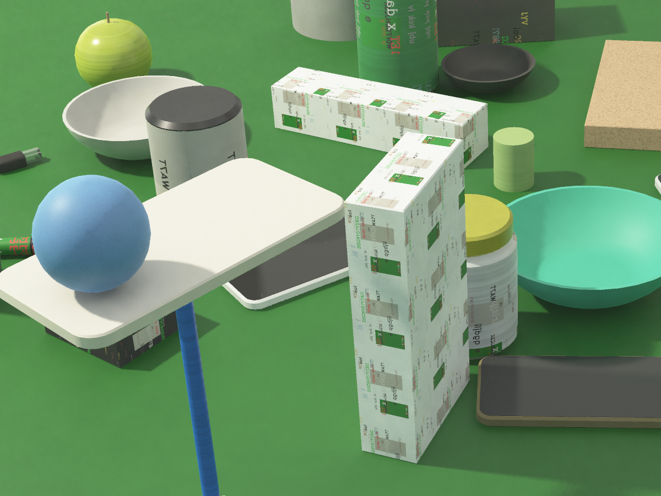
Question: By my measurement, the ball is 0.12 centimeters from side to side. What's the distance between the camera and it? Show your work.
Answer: 0.12 centimeters can't be right, so I'll go by the picture.
True size ≈ 5.6 cm
Endpoints: (32, 233), (150, 233)
Size in pixels = 150 − 32 = 118 px
Focal length ≈ 1490 px
Distance from the camera = focal length × true size ÷ size in pixels = 1490 × 5.6 ÷ 118 = 70.7 cm
